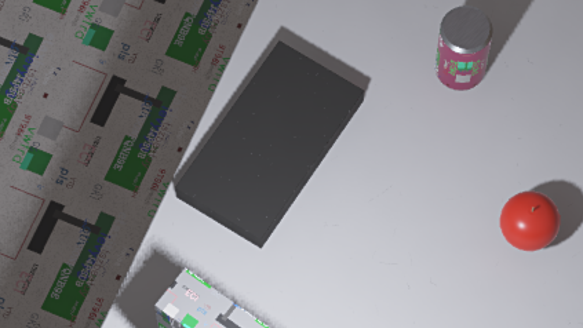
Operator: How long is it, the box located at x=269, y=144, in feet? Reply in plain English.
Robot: Along its longest axis, the box located at x=269, y=144 measures 0.8 feet.
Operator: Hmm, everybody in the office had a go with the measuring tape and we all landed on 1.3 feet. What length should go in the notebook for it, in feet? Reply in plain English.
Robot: The longest visible dimension of the box located at x=269, y=144 is 1.3 feet.
